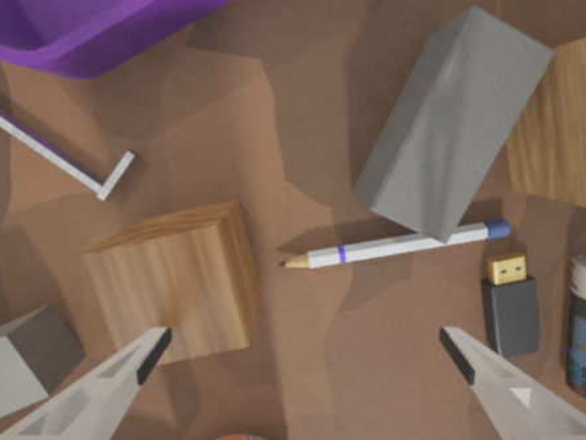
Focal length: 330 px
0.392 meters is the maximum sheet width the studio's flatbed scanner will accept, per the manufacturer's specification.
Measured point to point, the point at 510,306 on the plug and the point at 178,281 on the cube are 0.141 meters apart.
